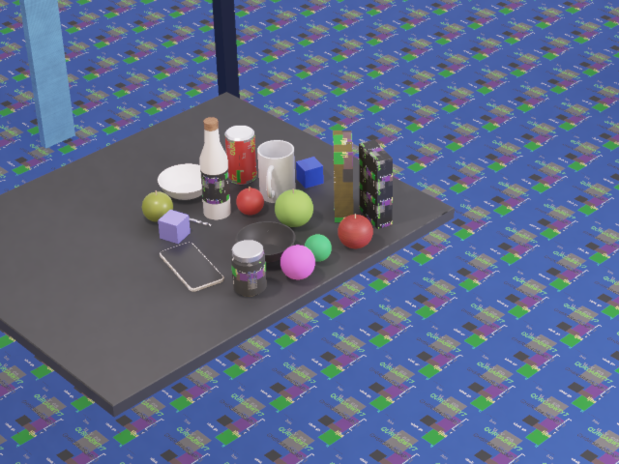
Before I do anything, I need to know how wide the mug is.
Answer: 0.08 metres
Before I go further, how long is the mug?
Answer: 0.13 metres
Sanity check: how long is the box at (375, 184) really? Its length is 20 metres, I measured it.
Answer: Roughly 0.18 metres. The 20 metres figure must have the wrong number or unit.
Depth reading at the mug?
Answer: 3.15 metres
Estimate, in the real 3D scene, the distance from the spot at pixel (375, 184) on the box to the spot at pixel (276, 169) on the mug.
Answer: 0.24 metres
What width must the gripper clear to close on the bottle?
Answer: 0.06 metres
